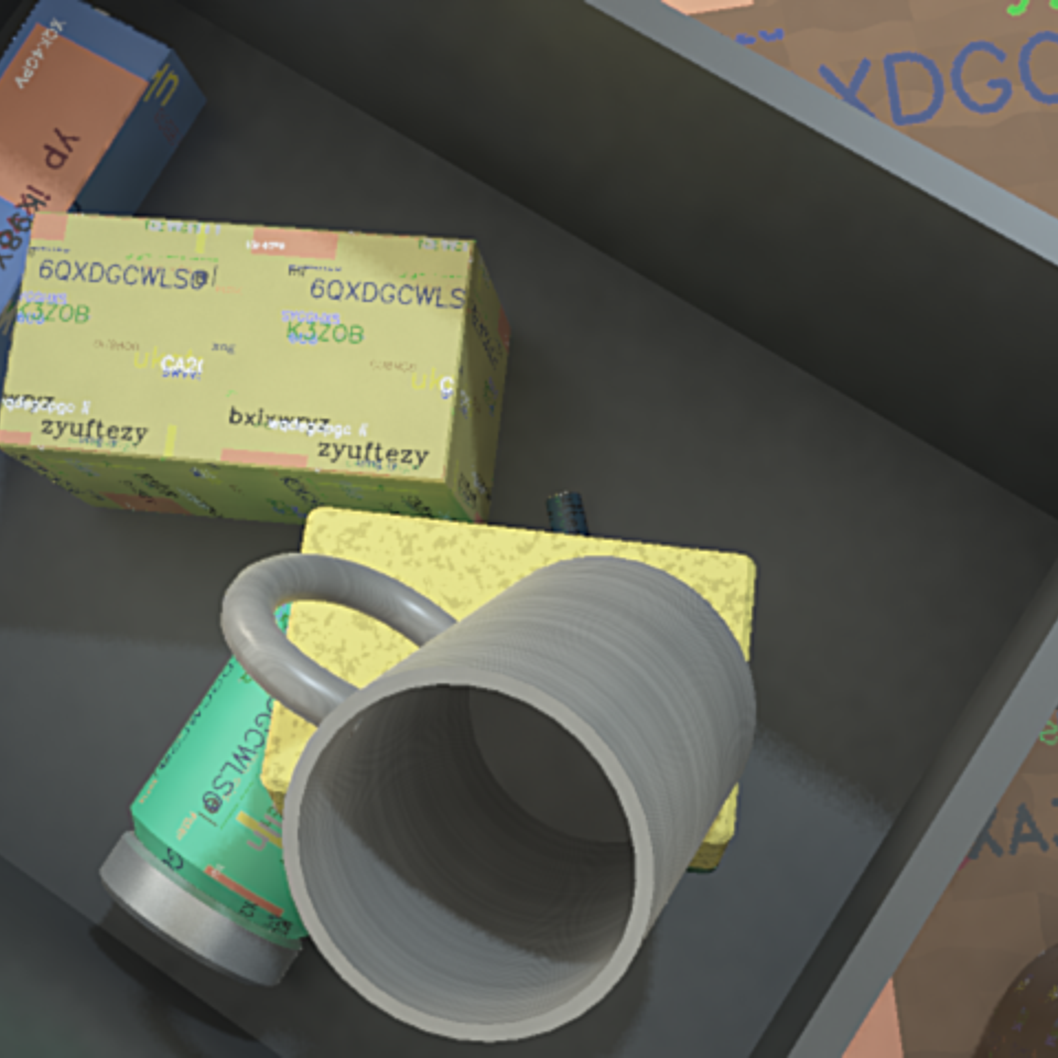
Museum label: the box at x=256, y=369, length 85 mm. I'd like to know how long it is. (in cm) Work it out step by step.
Real size = 8.5 cm (your figure)
There's nothing to calculate: the length is 8.5 cm.
